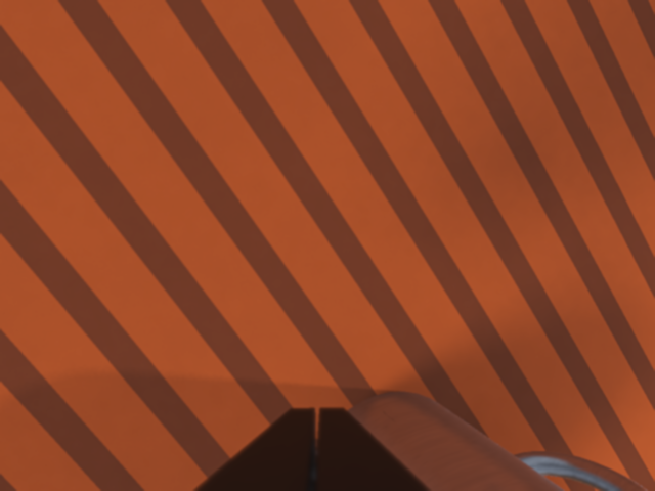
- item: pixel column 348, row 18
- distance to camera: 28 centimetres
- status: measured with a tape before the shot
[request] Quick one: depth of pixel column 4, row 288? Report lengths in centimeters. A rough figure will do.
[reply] 24 centimetres from the camera.
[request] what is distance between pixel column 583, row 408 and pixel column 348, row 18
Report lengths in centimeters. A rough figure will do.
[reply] I get 27 centimetres.
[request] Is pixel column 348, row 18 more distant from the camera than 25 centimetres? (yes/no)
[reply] yes
